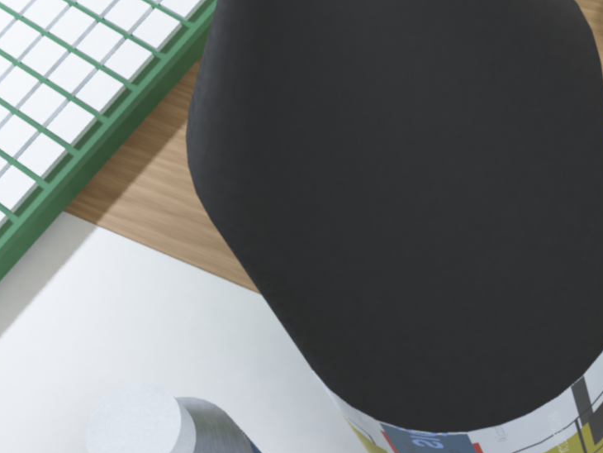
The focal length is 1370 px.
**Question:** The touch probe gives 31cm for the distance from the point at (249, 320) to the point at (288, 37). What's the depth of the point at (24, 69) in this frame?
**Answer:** approx. 62cm

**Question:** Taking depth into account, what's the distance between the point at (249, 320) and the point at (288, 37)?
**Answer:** 31cm

